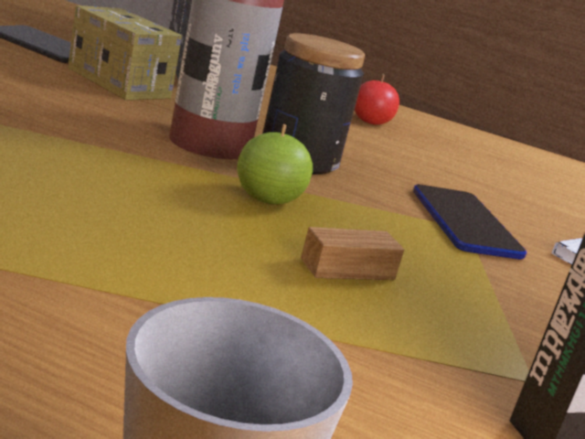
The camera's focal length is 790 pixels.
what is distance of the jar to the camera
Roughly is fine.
78 cm
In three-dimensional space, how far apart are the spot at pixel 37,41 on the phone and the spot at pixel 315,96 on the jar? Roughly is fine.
45 cm
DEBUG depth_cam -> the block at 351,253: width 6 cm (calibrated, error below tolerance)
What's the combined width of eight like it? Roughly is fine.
48 cm
